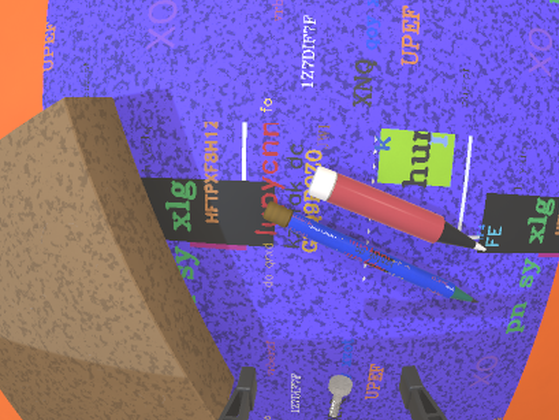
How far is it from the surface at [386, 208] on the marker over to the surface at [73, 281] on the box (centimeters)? The distance is about 15.7 cm.
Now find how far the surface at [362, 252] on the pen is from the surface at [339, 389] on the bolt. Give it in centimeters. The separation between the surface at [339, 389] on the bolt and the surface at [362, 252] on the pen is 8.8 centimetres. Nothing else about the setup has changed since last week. I get 8.8 cm.
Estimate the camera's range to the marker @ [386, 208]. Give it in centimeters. 17 cm.
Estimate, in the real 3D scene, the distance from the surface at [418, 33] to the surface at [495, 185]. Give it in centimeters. 9 cm
